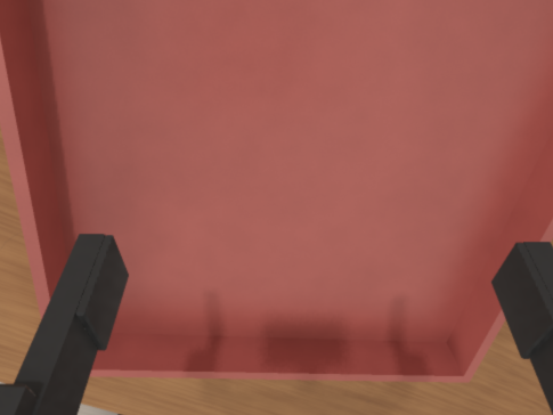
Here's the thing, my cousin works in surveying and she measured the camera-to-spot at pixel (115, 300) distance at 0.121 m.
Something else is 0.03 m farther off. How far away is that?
0.151 m
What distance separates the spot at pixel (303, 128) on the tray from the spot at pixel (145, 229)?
0.113 m
